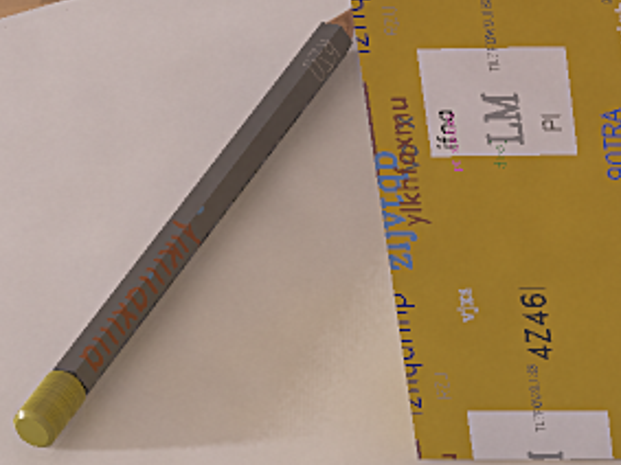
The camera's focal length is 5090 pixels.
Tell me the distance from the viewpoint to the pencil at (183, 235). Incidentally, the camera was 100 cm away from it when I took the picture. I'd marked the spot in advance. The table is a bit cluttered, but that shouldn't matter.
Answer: The answer is 100 cm.
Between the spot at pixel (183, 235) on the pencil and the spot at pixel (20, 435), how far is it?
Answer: I get 6 cm.
